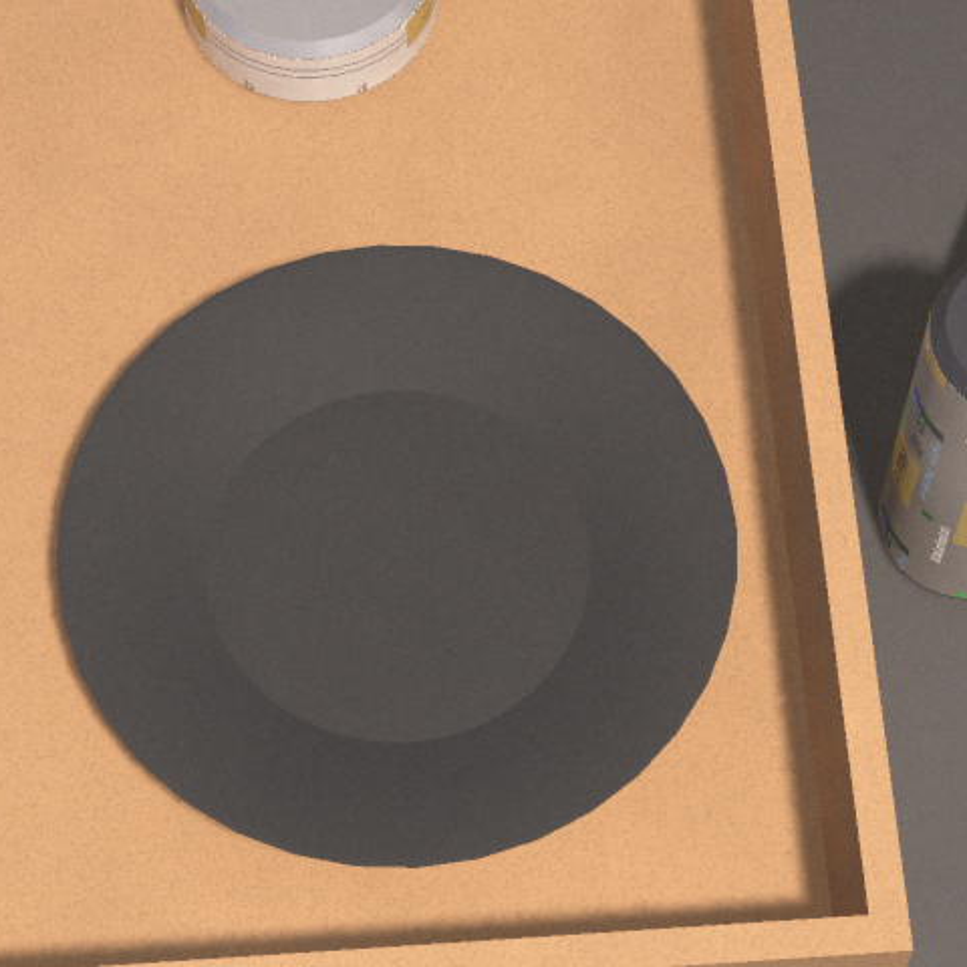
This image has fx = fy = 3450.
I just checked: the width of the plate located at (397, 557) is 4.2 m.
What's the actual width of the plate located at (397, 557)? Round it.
That 4.2 m doesn't fit this picture. I'd estimate 0.21 m.

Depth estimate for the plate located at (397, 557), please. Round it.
1.06 m or so.

